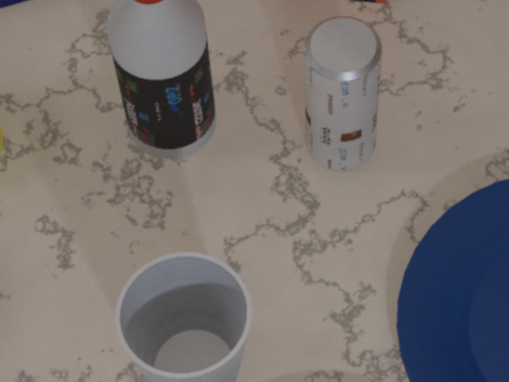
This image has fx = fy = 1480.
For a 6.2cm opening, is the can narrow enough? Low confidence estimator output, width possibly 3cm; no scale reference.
Yes.
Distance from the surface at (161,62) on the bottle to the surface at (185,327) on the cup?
Approx. 18.8cm.
